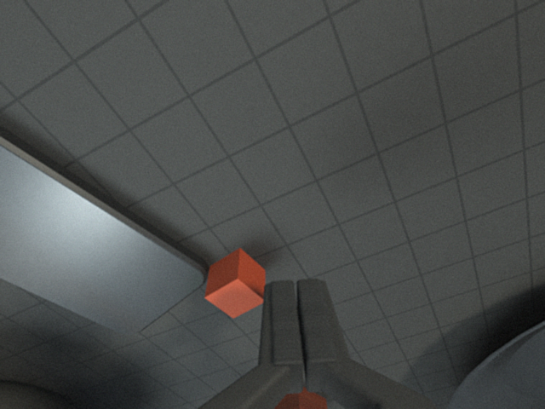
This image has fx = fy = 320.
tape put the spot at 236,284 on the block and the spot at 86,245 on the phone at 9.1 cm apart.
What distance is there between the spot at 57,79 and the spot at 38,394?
It comes to 27.4 cm.
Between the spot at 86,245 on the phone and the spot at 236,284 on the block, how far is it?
Based on your figure, 9.1 cm.
